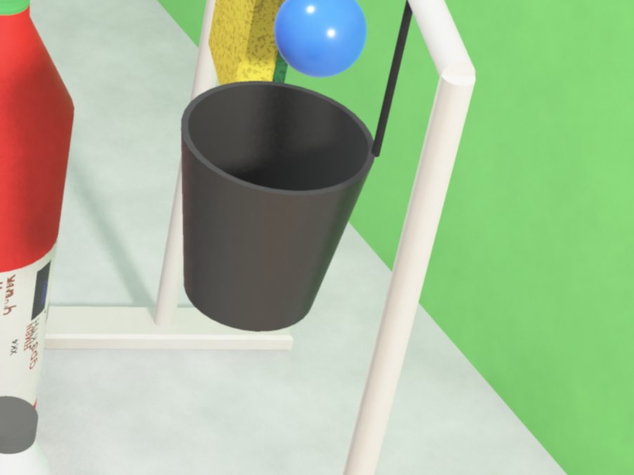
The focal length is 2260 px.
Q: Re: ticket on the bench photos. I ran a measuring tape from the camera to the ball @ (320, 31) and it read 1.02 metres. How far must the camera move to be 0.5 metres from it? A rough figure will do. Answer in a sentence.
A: Going by the figure you gave, it's 0.52 metres.
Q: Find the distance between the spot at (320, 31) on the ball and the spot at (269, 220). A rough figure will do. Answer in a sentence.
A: The straight-line distance between the spot at (320, 31) on the ball and the spot at (269, 220) is 0.13 metres.
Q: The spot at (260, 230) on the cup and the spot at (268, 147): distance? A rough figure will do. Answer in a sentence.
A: Taking depth into account, the spot at (260, 230) on the cup and the spot at (268, 147) are 0.07 metres apart.
